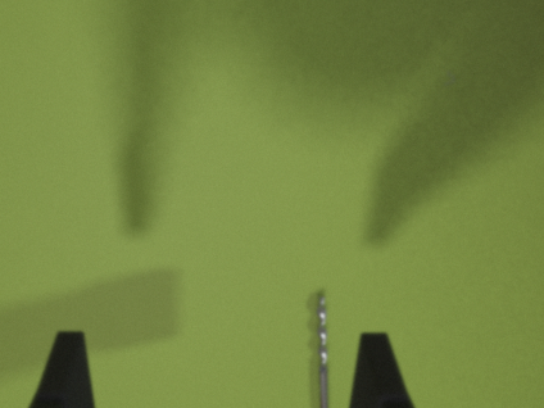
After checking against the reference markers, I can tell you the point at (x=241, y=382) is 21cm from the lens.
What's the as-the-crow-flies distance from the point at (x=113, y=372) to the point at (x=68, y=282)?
4.1cm
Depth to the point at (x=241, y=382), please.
21cm
